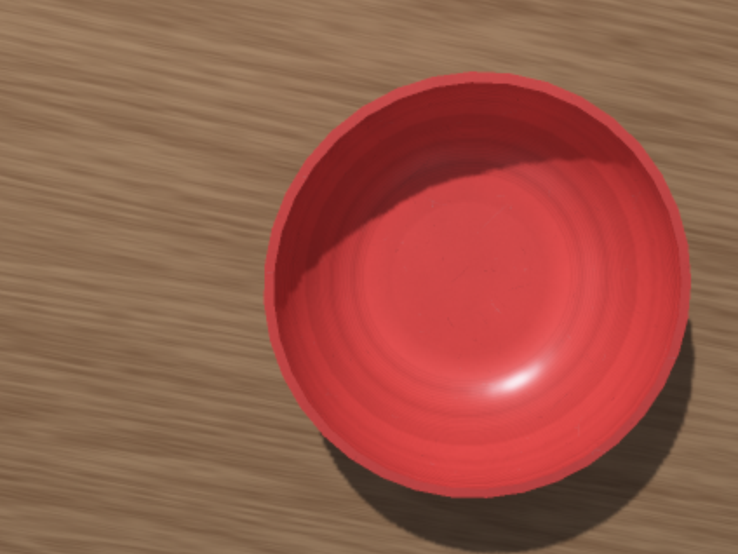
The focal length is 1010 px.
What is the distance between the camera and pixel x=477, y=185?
33.7cm or so.
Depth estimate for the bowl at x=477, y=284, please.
34.1cm from the camera.
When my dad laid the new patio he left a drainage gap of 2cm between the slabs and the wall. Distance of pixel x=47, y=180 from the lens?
34.1cm or so.
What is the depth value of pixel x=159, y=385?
Roughly 34.9cm from the viewpoint.
